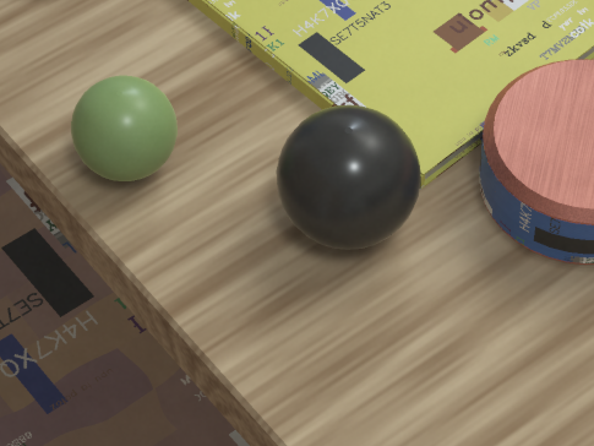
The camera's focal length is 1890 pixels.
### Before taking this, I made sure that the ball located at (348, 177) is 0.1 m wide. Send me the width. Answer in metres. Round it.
0.1 m

